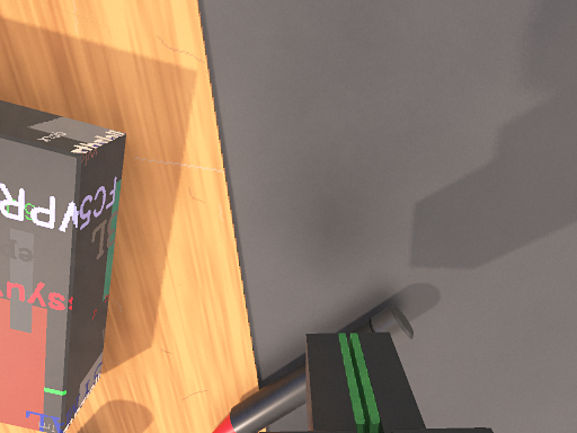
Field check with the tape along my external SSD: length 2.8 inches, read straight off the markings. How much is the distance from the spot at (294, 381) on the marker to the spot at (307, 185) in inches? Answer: ~2.7 inches.
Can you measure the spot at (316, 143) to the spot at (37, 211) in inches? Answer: ~3 inches.
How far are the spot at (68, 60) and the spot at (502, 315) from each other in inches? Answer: ~6.3 inches.
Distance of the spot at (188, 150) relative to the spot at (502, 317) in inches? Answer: ~4.7 inches.
